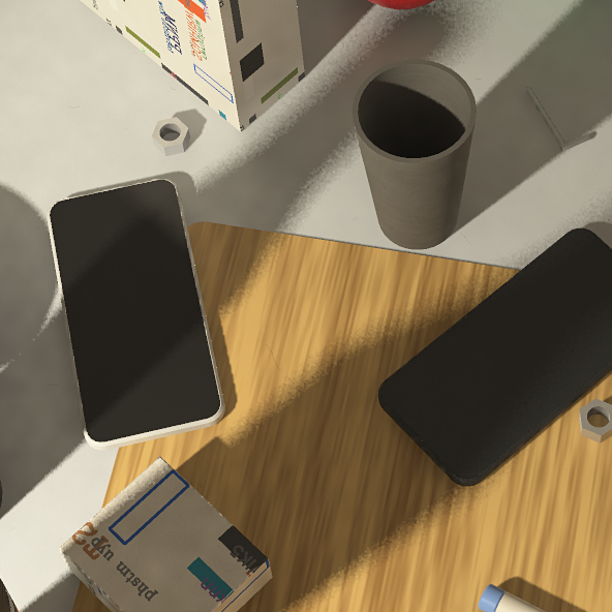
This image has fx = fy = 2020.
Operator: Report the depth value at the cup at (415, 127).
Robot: about 114 centimeters
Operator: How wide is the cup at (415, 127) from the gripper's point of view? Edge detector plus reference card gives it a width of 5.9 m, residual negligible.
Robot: Roughly 5.9 centimeters. The 5.9 m figure must have the wrong number or unit.
